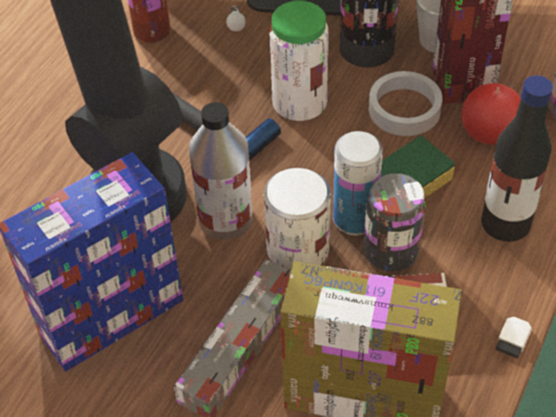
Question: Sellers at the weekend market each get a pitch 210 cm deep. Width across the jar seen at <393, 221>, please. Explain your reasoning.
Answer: Distance from the camera ≈ 119.2 cm
Opposite edges: (365, 220), (422, 224)
Apparent span = √((422 − 365)² + (224 − 220)²) = 57 px
Focal length ≈ 1070 px
True span = distance from the camera × apparent span / focal length = 119.2 × 57 / 1070 = 6.3 cm
